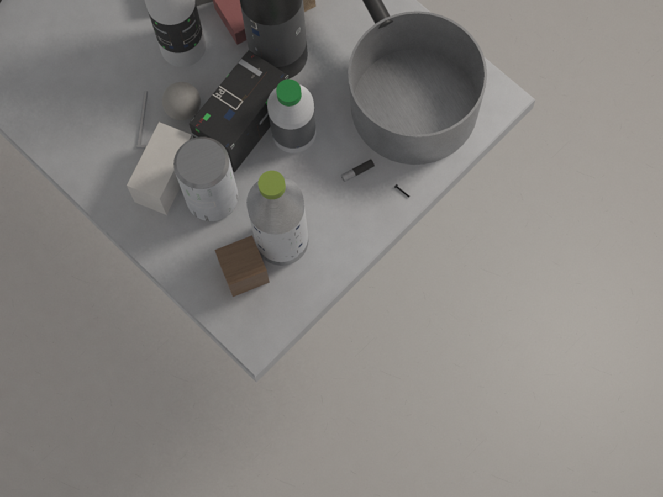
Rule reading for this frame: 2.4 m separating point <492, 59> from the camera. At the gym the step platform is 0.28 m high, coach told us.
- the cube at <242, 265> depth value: 1.46 m
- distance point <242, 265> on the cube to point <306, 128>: 0.18 m
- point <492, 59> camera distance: 2.4 m
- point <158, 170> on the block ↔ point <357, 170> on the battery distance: 0.24 m
